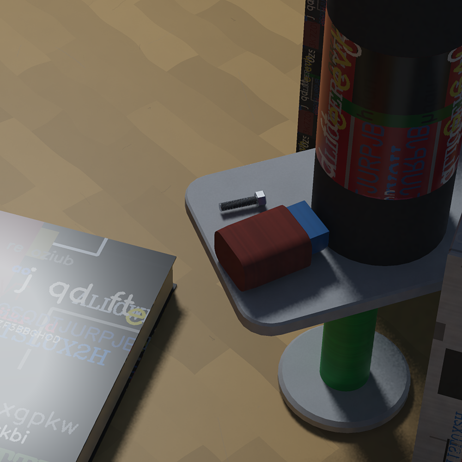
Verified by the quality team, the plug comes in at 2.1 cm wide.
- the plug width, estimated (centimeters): 2.1
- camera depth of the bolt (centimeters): 49.4
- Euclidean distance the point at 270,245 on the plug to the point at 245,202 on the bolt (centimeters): 3.1
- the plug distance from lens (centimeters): 46.7
